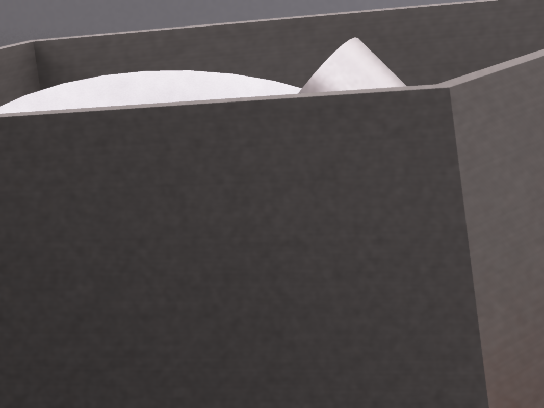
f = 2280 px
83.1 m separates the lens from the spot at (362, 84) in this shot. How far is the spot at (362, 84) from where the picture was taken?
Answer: Roughly 83.1 cm. The 83.1 m figure must have the wrong number or unit.
